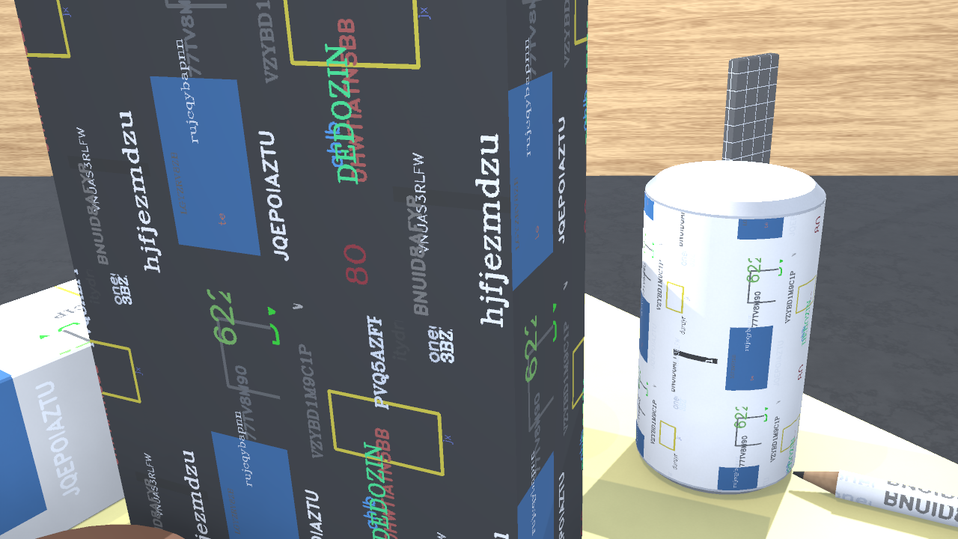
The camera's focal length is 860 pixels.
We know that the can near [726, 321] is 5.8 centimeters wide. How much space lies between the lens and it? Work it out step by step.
Physical size = 5.8 cm (given)
Edges: (640, 316), (809, 336)
Size in pixels = sqrt((809 - 640)**2 + (336 - 316)**2) = 170 px
Distance from the camera = focal length * physical size / size in pixels = 860 * 5.8 / 170 = 29.3 cm
